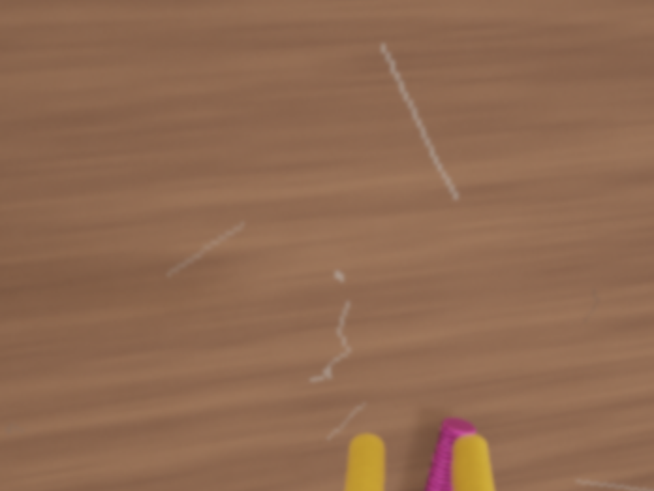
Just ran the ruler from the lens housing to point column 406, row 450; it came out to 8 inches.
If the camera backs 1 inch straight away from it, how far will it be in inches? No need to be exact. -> 9 inches.
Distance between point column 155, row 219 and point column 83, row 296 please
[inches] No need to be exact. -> Roughly 1 inch.
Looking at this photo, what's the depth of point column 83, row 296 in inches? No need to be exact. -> Roughly 7 inches.
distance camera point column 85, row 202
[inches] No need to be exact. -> Roughly 7 inches.
